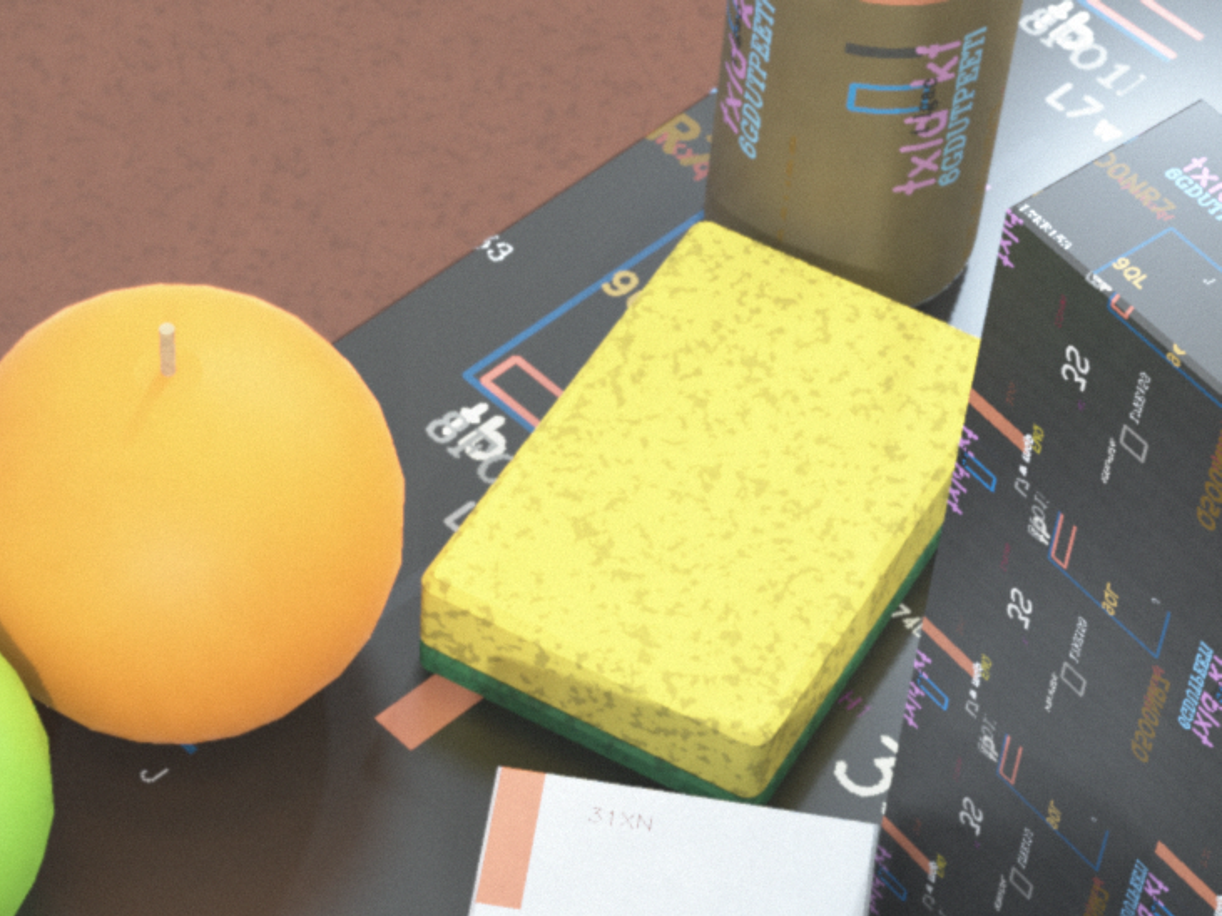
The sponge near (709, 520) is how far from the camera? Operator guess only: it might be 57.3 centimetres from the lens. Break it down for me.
Real size: about 7.0 cm
Endpoints: (554, 405), (884, 625)
Apparent size = sqrt((884 - 554)^2 + (625 - 405)^2) = 397 px
Focal length: about 3900 px
Distance from the camera = focal length * real size / apparent size = 3900 * 7.0 / 397 = 68.8 cm
